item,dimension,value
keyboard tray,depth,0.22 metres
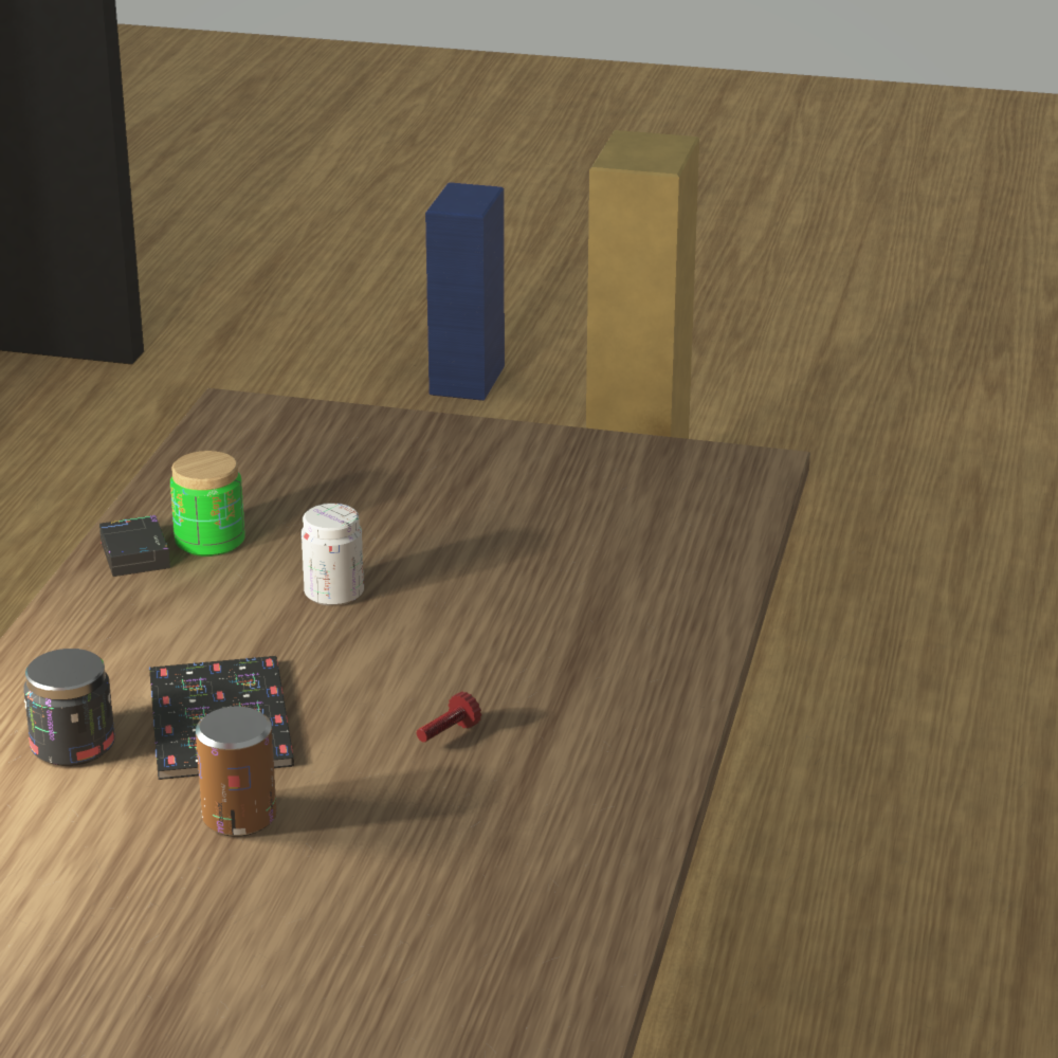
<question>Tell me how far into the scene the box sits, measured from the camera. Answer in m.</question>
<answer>2.87 metres</answer>
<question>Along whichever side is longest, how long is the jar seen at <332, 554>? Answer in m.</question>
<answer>0.12 metres</answer>
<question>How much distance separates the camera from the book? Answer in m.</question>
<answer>2.62 metres</answer>
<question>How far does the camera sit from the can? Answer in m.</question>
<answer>2.37 metres</answer>
